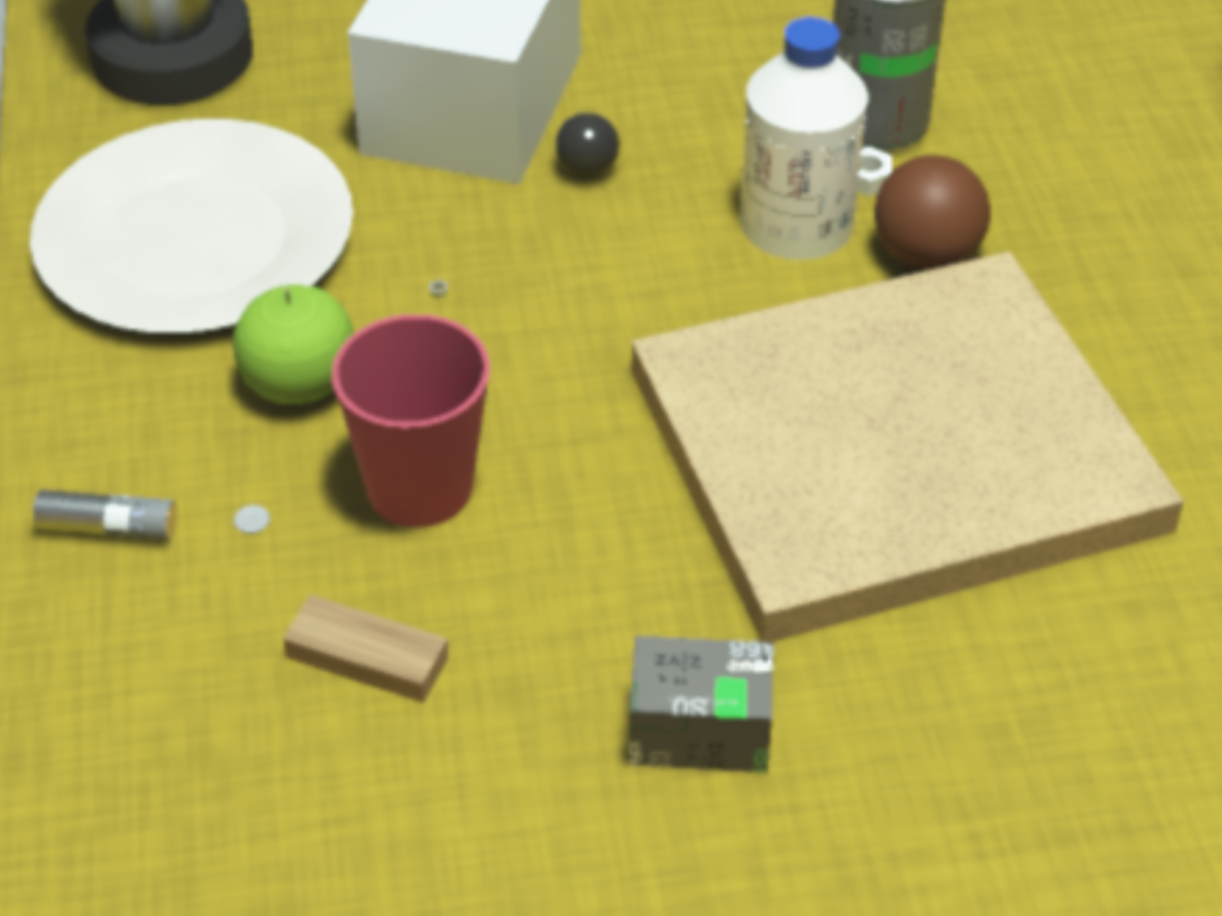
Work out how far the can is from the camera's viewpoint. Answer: 131 centimeters
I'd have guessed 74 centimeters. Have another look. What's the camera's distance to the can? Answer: 131 centimeters
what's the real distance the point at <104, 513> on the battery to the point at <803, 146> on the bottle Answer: 43 centimeters
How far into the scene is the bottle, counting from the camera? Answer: 125 centimeters
